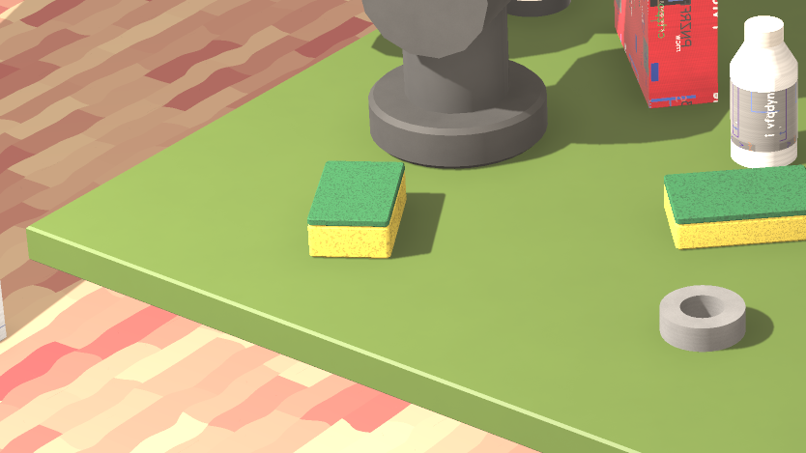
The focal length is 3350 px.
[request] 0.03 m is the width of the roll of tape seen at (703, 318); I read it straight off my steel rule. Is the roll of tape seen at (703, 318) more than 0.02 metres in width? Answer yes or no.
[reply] yes
